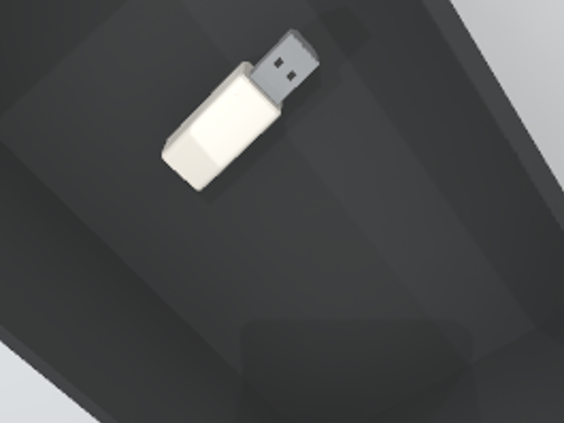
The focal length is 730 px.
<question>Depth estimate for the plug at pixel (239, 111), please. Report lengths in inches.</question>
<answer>Roughly 6 inches.</answer>
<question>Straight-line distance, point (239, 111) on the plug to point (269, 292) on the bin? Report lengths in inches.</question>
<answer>Roughly 2.1 inches.</answer>
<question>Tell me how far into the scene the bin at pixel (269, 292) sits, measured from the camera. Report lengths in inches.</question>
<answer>Roughly 7.3 inches.</answer>
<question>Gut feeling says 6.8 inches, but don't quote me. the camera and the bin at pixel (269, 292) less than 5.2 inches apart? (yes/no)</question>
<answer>No.</answer>
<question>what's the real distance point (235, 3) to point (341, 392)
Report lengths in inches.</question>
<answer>Roughly 4.1 inches.</answer>
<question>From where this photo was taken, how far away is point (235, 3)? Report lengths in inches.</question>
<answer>Roughly 6.2 inches.</answer>
